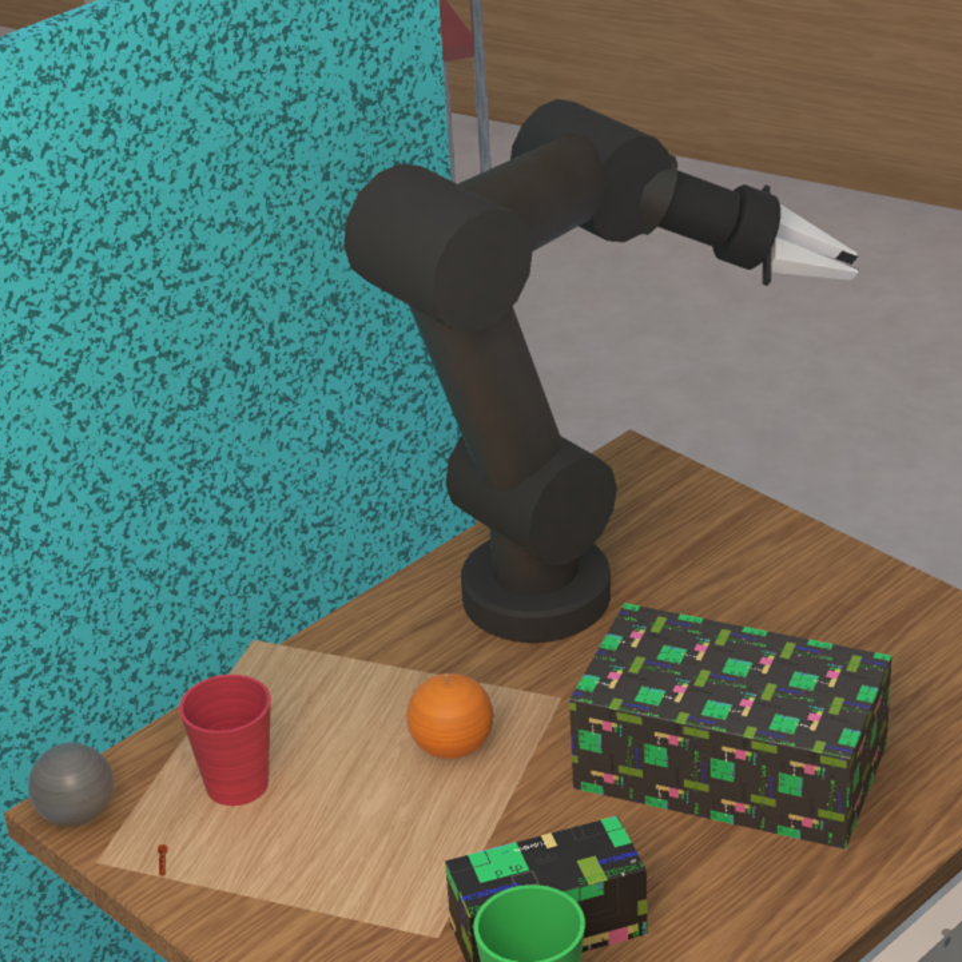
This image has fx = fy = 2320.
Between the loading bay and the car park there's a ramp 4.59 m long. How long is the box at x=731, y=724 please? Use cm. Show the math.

Depth ≈ 184.6 cm
Edge pixels: (576, 687), (881, 755)
Apparent span = sqrt((881 - 576)^2 + (755 - 687)^2) = 312 px
True span = depth * apparent span / focal length = 184.6 * 312 / 2320 = 24.8 cm
